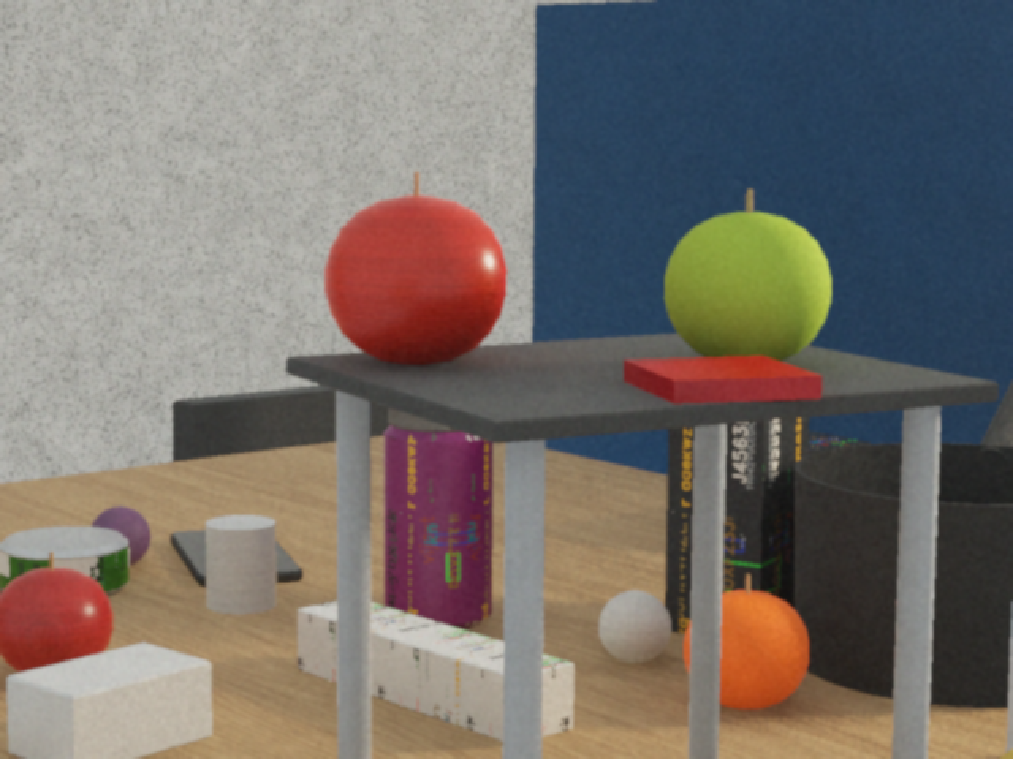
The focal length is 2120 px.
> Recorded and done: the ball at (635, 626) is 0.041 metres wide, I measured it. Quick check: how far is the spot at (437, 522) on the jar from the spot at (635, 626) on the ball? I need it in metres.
around 0.147 metres
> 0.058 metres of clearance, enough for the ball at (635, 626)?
yes
